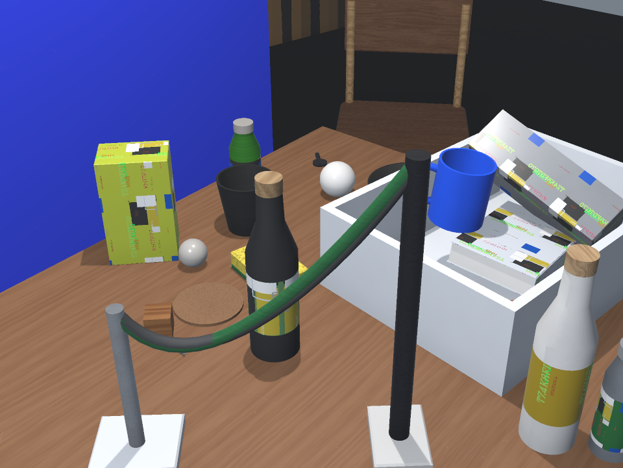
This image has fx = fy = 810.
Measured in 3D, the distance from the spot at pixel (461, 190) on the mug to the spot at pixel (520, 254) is 11 cm.
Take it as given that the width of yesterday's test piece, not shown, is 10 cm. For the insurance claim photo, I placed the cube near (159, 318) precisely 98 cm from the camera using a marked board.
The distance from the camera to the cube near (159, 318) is 98 cm.
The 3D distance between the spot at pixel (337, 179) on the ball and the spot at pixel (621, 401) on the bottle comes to 60.2 cm.
